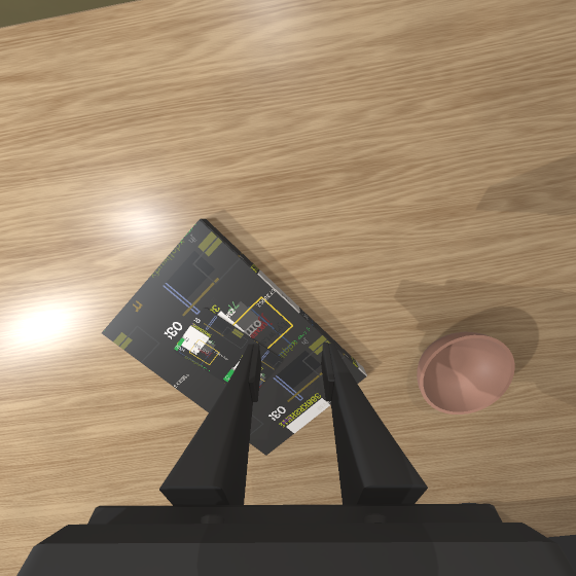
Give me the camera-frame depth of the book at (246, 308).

21.8cm

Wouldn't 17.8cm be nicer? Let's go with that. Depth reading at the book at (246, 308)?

21.8cm

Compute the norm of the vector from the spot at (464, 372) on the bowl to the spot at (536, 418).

11cm

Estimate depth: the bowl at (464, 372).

24.8cm

